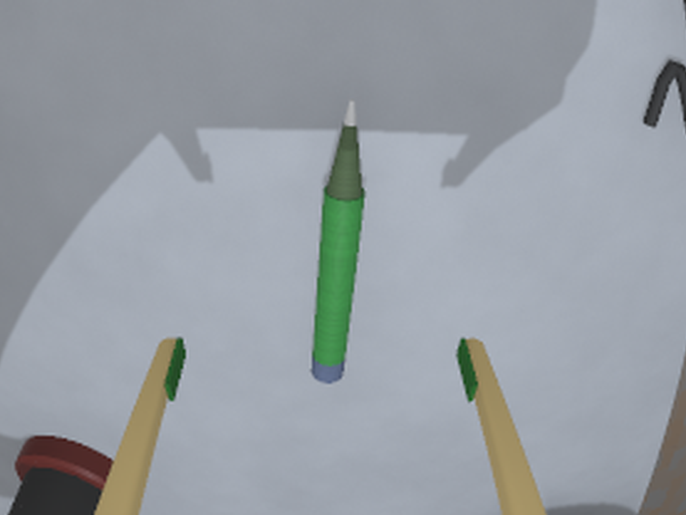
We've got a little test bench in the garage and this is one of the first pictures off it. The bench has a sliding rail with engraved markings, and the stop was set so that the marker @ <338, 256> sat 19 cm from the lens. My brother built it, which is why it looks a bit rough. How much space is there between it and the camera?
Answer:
19 cm
